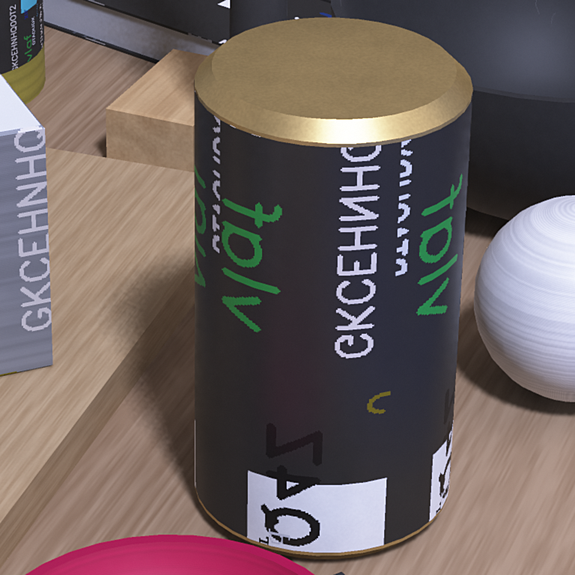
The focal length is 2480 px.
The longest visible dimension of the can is 13.4 centimetres.
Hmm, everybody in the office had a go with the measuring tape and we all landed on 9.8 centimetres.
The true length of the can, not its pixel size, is 9.8 centimetres.
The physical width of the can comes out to 4.7 centimetres.
